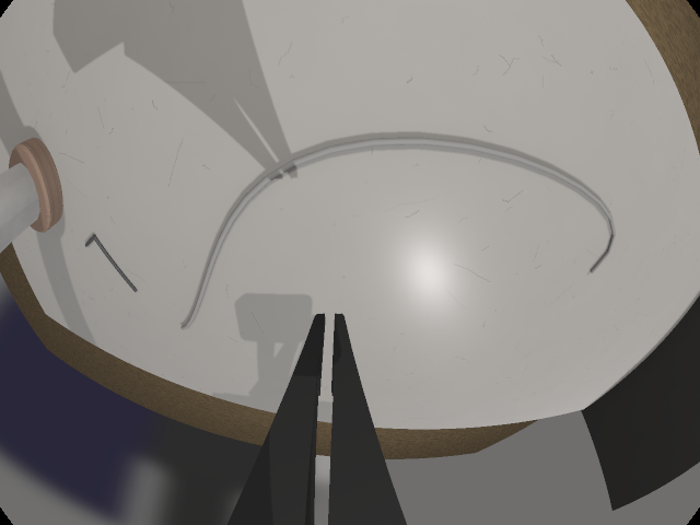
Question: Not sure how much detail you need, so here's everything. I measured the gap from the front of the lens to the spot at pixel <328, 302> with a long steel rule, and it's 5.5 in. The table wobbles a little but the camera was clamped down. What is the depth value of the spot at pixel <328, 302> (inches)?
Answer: 5.5 in

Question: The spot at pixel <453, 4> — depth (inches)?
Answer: 2.2 in

